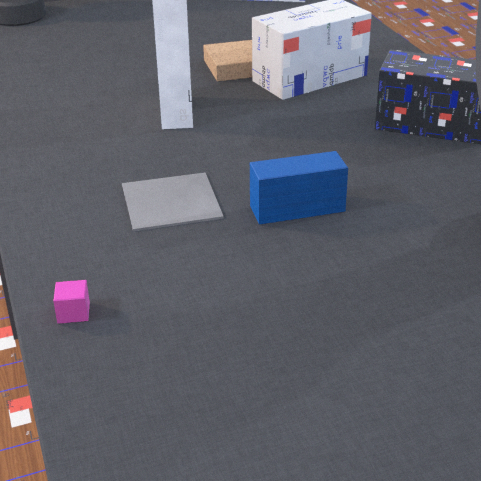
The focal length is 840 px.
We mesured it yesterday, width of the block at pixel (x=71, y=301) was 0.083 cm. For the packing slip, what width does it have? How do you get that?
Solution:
0.083 cm can't be right, so I'll go by the picture.
Distance from the camera ≈ 66.4 cm
Opposite edges: (54, 303), (89, 300)
Span in the image = √((89 − 54)² + (303 − 300)²) = 35 px
Physical span = distance from the camera × span in the image ÷ focal length = 66.4 × 35 ÷ 840 = 2.8 cm
